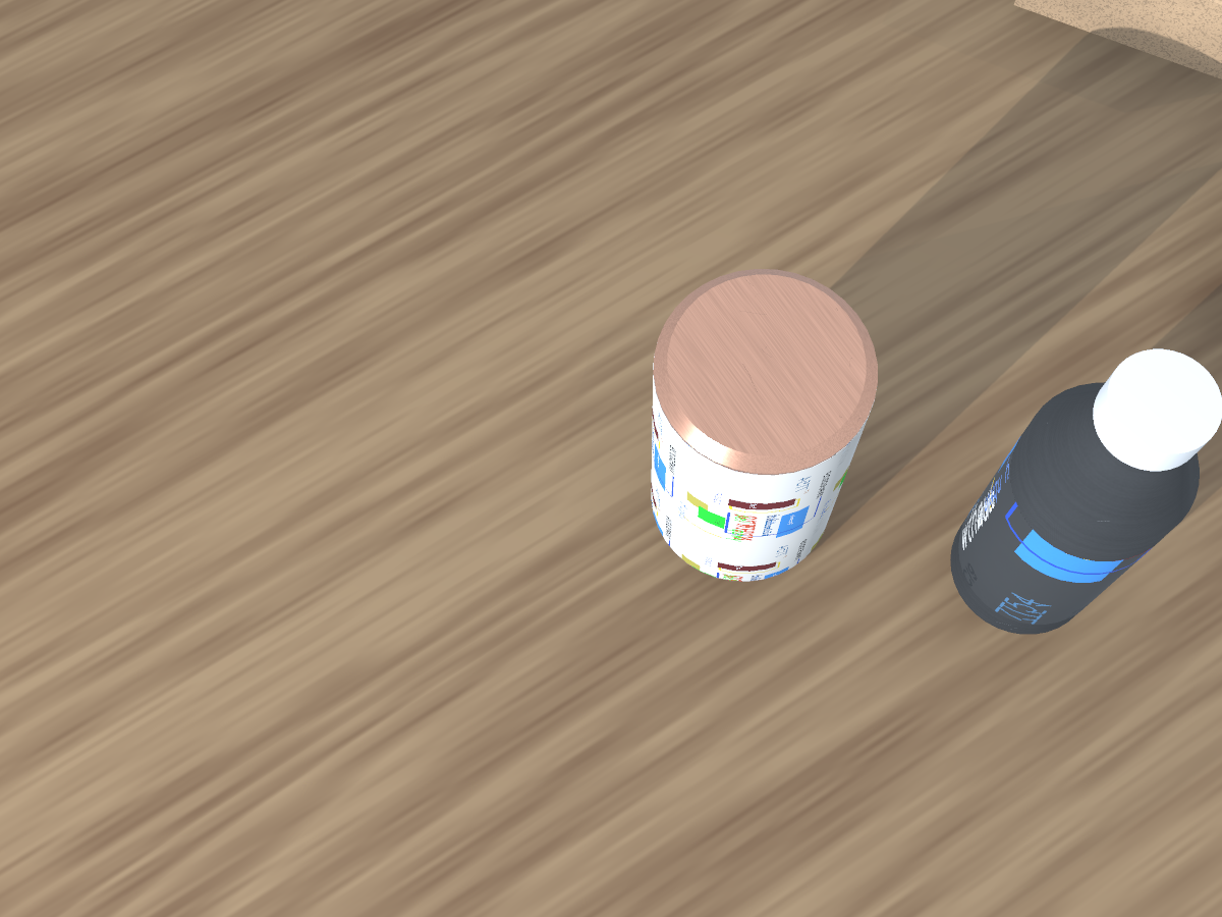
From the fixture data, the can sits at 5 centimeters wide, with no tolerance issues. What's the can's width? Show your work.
Physical span = 5.0 cm (your figure)
So the width is 5.0 cm.
